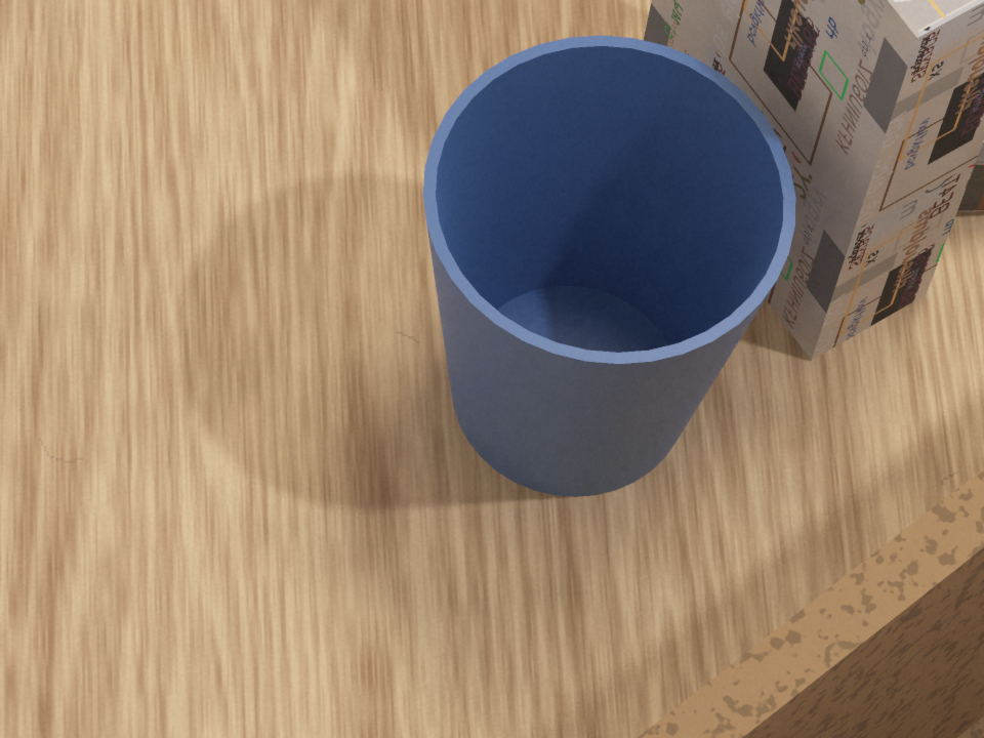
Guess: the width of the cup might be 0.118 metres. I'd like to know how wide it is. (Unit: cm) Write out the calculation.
Depth ≈ 93.4 cm
Endpoints: (436, 287), (793, 235)
Apparent size = √((793 − 436)² + (287 − 235)²) = 361 px
Focal length ≈ 3900 px
Actual size = depth × apparent size ÷ focal length = 93.4 × 361 ÷ 3900 = 8.6 cm
